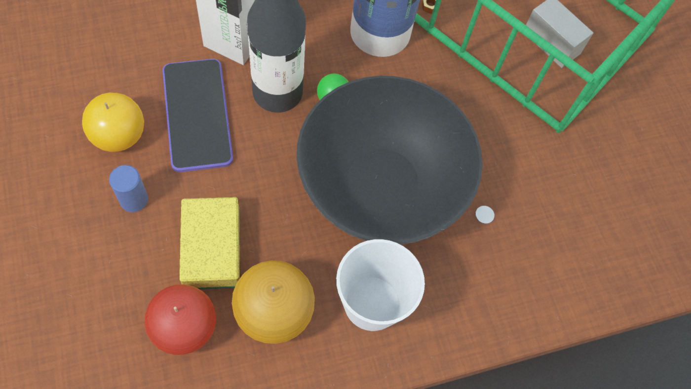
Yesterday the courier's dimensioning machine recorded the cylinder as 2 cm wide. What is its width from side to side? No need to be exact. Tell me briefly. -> 2 cm
